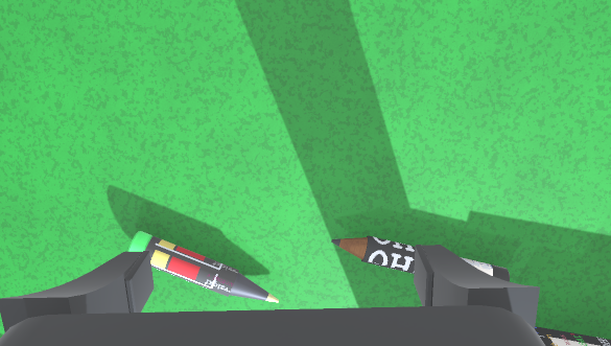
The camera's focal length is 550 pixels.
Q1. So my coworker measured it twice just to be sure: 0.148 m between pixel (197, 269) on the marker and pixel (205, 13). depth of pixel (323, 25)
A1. About 0.303 m

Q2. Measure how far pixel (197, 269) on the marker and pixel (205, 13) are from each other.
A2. 0.148 m

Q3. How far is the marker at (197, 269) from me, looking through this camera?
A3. About 0.33 m

